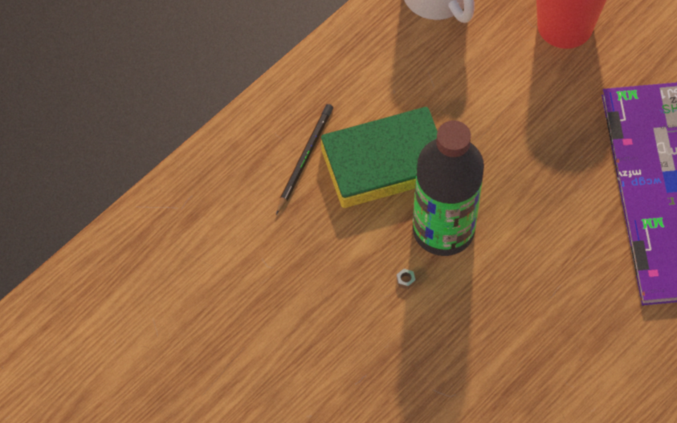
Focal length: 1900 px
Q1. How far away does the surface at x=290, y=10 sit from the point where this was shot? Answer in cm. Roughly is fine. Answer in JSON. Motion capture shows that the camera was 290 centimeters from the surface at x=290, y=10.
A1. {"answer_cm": 290}

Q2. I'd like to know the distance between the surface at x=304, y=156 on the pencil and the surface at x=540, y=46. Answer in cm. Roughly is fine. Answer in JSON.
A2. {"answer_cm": 29}

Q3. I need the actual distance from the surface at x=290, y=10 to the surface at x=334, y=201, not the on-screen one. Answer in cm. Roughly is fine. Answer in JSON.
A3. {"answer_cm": 97}

